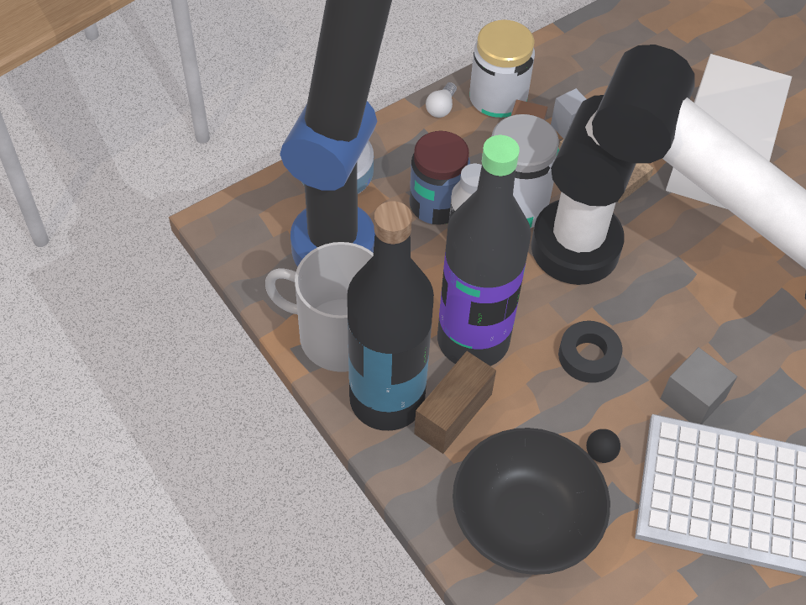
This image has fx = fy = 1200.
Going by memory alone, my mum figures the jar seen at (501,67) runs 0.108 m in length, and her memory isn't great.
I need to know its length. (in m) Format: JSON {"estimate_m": 0.111}
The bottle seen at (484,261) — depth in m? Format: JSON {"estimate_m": 1.064}
